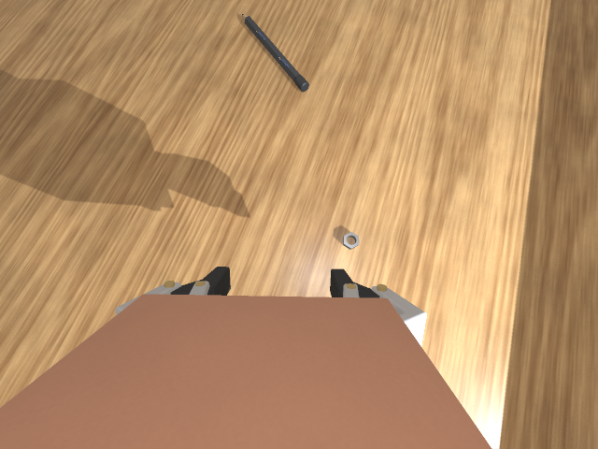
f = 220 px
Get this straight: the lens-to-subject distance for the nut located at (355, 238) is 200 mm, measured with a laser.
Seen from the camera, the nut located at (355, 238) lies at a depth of 200 mm.
